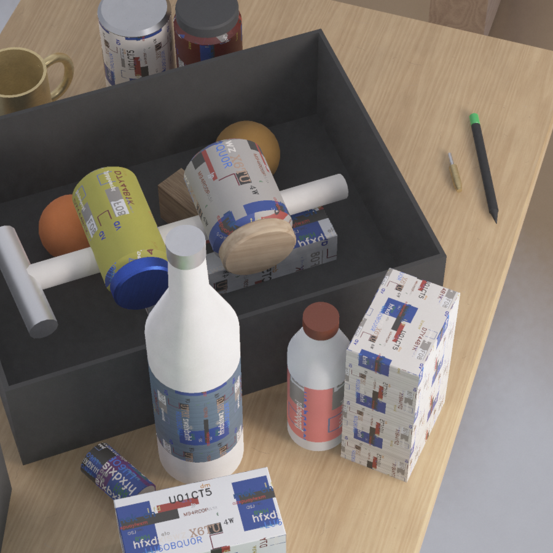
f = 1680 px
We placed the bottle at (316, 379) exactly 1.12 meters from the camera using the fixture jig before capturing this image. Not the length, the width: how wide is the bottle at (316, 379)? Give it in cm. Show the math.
Depth ≈ 112.0 cm (as stated)
Edges: (287, 373), (344, 378)
Span in pixels = √((344 − 287)² + (378 − 373)²) = 57 px
Physical span = depth × span in pixels ÷ focal length = 112.0 × 57 ÷ 1680 = 3.8 cm
